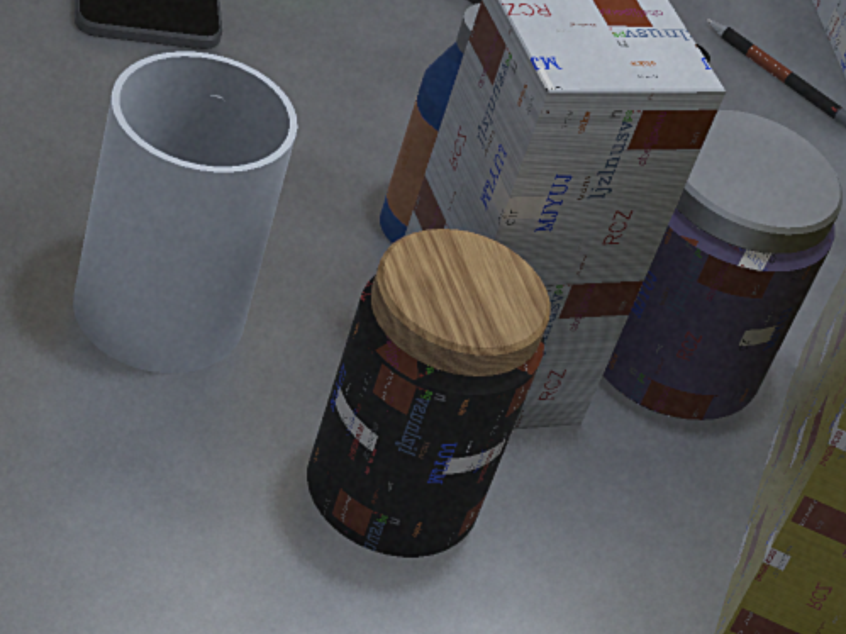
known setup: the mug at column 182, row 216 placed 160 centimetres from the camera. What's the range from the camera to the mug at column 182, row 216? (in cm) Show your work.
Depth ≈ 160.0 cm, as given
No estimate is needed, so the answer is 160.0 cm.
